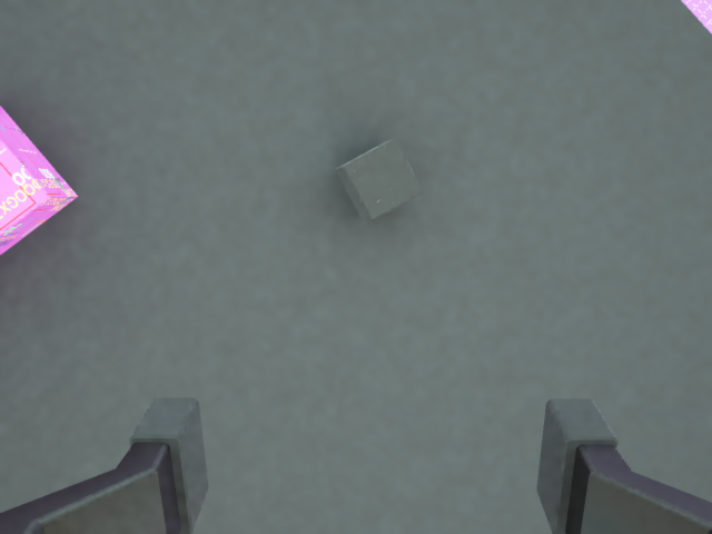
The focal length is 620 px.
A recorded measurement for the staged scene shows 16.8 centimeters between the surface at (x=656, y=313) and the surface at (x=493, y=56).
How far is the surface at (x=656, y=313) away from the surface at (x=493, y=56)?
16.8 centimeters
